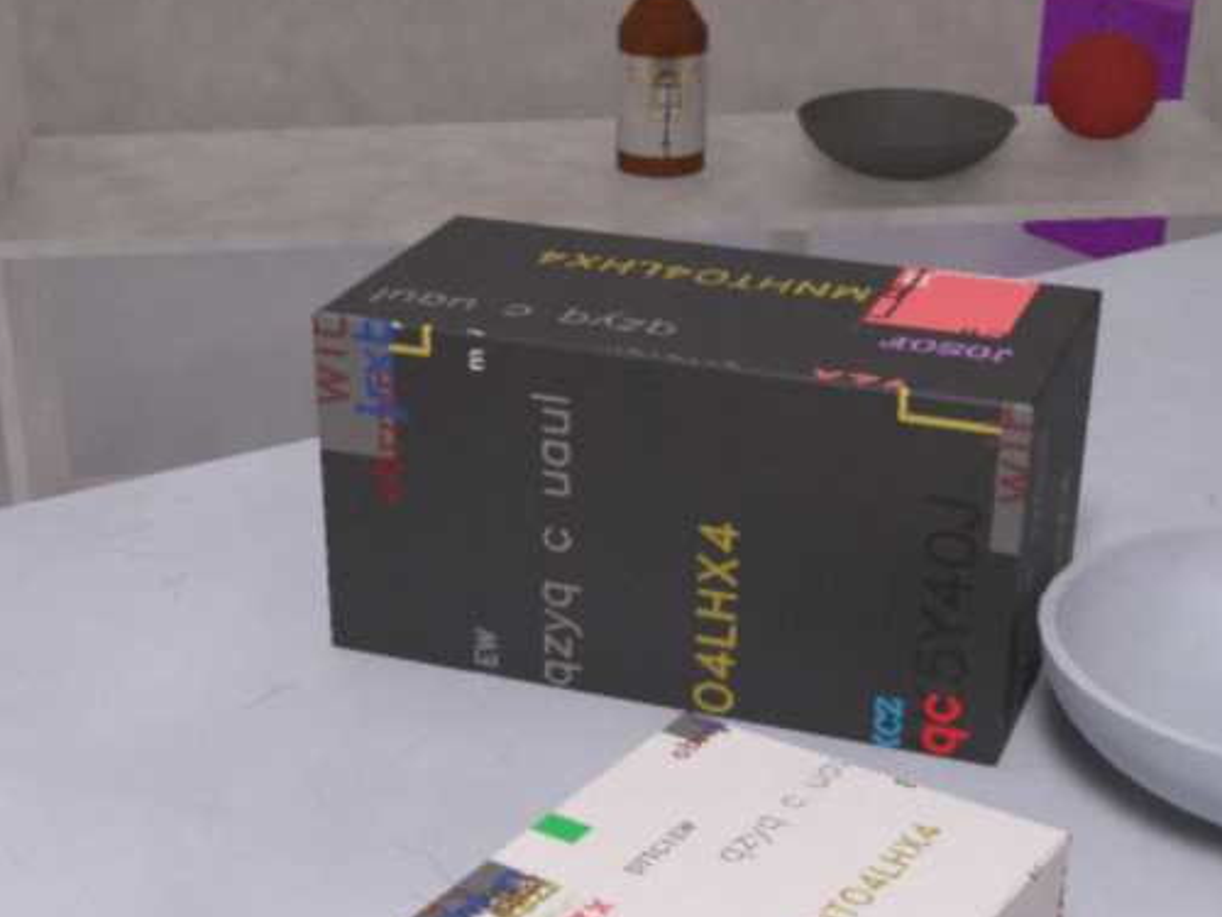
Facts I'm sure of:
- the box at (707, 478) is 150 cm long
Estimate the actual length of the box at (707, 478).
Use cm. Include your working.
150 cm can't be right, so I'll go by the picture.
Distance ≈ 45.7 cm
Edge pixels: (321, 444), (1073, 531)
Size in pixels = √((1073 - 321)² + (531 - 444)²) = 757 px
Focal length ≈ 2320 px
Physical size = distance × size in pixels / focal length = 45.7 × 757 / 2320 = 14.9 cm
